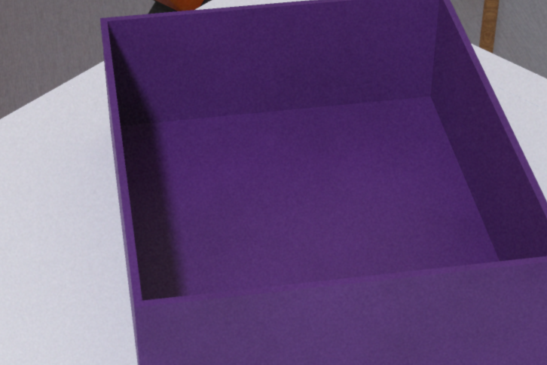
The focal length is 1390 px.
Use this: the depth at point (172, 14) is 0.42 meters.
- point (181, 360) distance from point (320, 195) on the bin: 0.095 meters
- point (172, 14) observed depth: 0.42 meters
